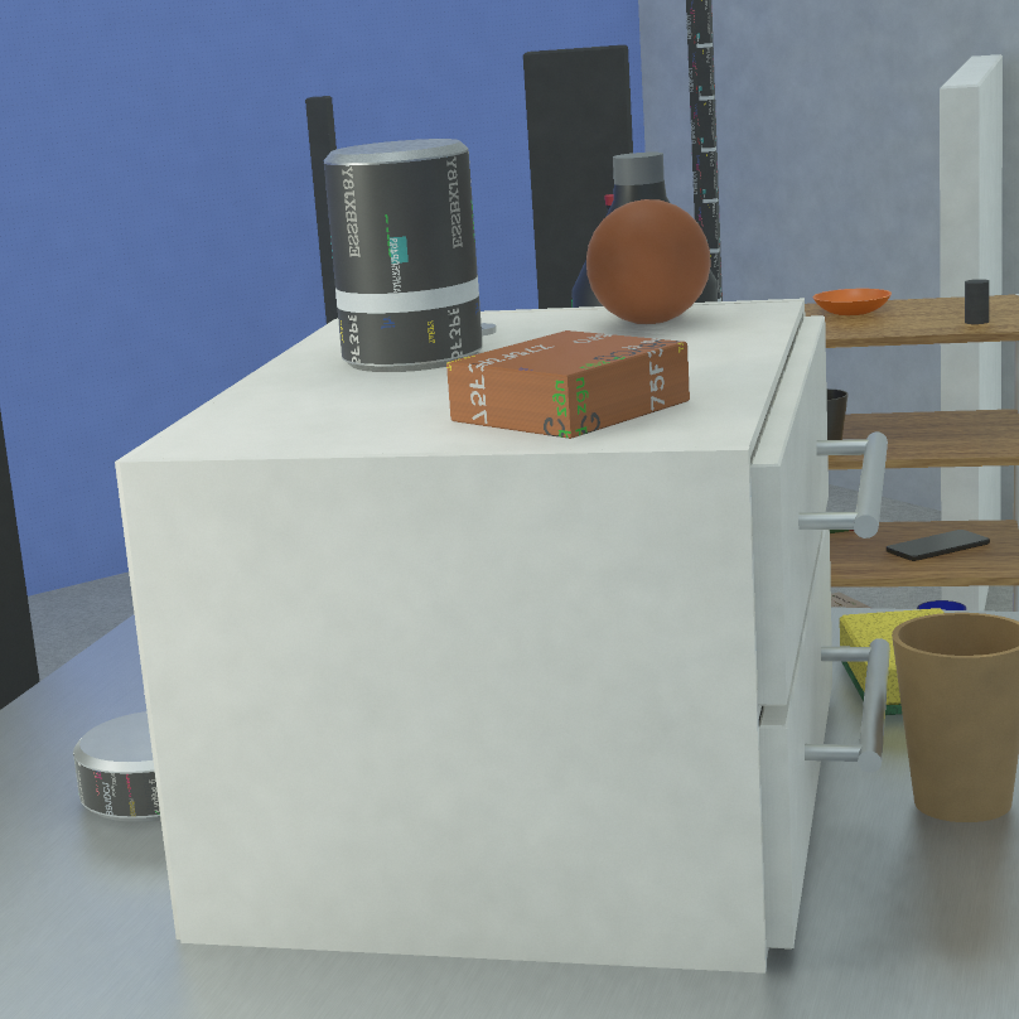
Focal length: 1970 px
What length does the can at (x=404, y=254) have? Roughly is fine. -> roughly 4 inches
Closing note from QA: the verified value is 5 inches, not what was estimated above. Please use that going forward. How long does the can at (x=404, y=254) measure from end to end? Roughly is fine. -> 5 inches
